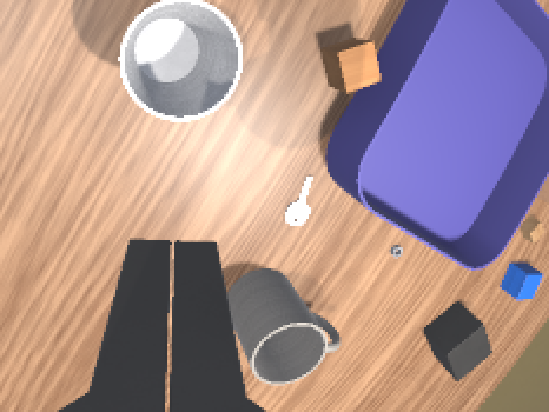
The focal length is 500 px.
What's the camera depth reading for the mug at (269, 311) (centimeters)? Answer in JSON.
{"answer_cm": 45.2}
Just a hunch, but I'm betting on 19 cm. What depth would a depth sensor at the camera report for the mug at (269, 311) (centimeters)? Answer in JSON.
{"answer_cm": 45.2}
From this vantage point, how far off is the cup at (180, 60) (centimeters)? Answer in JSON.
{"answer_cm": 40.5}
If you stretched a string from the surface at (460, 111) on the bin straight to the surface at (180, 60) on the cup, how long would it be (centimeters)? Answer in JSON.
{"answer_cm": 31.6}
